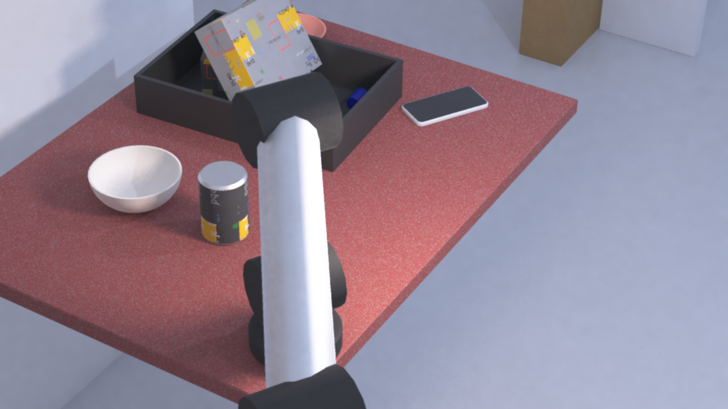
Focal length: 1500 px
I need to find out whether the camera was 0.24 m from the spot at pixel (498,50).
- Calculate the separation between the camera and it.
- about 4.26 m
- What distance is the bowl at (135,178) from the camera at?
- about 2.41 m
